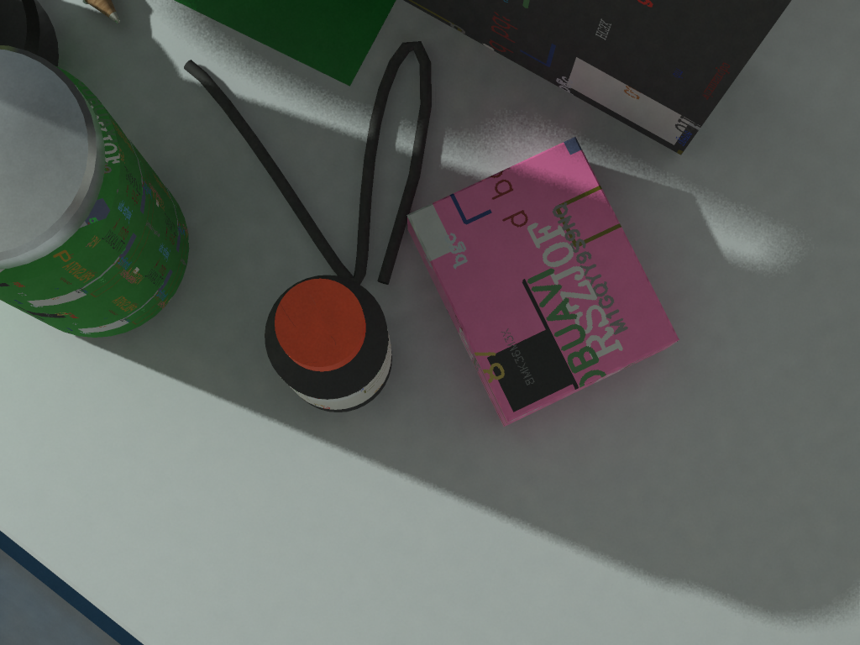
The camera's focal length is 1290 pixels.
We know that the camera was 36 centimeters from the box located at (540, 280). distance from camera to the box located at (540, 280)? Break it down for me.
Distance = 36.0 cm (from the question)
Answer: 36.0 cm
